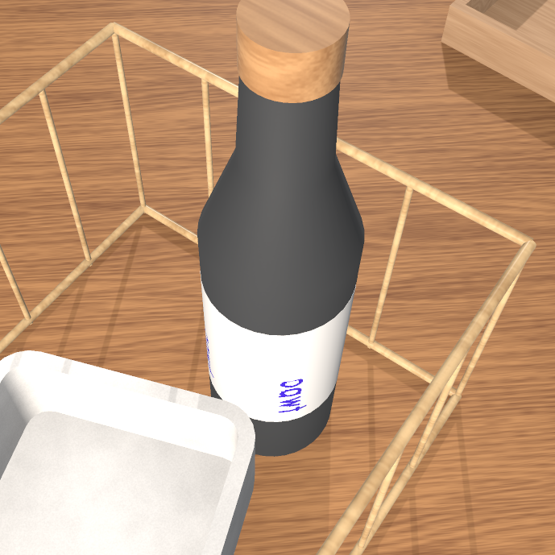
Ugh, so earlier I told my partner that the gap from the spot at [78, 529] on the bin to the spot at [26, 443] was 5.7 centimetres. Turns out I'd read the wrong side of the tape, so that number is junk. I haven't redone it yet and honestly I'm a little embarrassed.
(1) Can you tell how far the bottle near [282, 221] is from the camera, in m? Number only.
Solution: 0.258
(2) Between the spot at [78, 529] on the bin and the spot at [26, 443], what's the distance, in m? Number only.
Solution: 0.051
